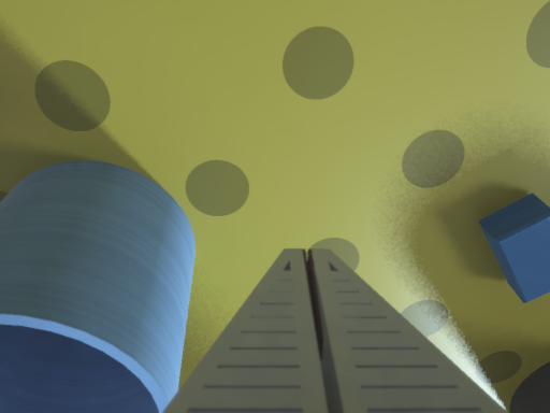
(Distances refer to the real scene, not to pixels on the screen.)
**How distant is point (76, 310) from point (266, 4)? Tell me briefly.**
approx 10.3 cm

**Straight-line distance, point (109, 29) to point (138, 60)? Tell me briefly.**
About 1.2 cm apart.

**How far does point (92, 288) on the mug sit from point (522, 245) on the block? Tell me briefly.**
Around 15.4 cm.

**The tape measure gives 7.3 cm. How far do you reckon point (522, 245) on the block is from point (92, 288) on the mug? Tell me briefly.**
7.3 cm

